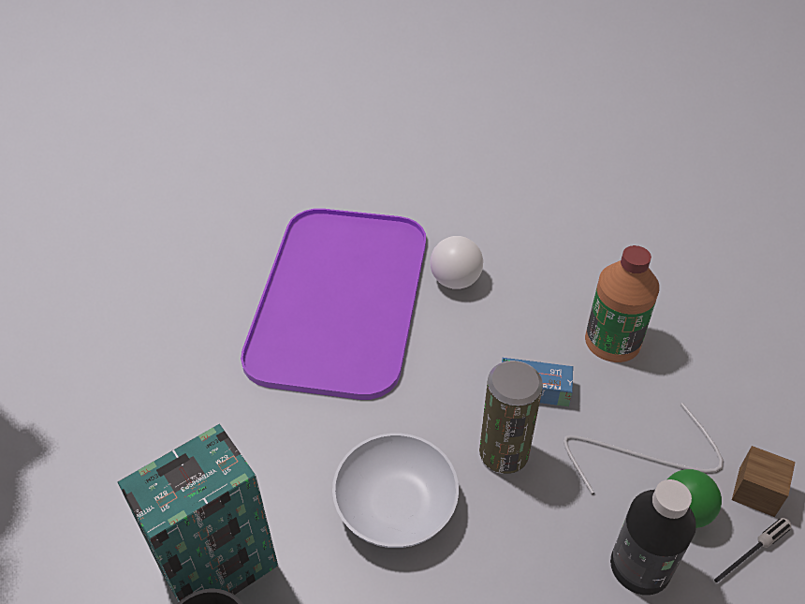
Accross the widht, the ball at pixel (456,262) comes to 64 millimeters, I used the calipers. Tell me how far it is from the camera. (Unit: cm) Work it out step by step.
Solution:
Physical size ≈ 6.4 cm (your figure)
Edge pixels: (431, 262), (482, 262)
Size in pixels = 482 - 431 = 51 px
Focal length ≈ 850 px
Depth = focal length × physical size / size in pixels = 850 × 6.4 / 51 = 106.7 cm
